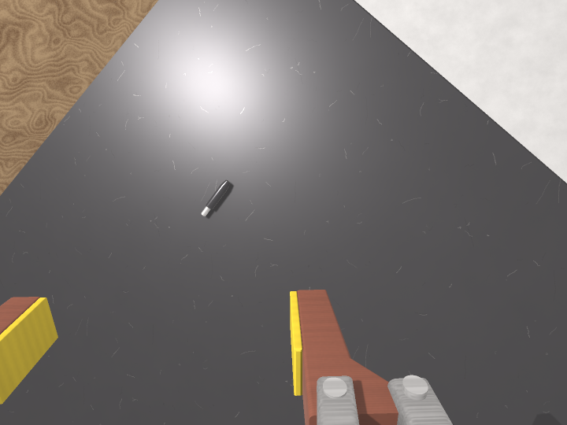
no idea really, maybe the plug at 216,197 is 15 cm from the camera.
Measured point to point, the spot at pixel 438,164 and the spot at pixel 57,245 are 42 cm apart.
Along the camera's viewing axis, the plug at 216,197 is 36 cm out.
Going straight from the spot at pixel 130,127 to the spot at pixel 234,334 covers 25 cm.
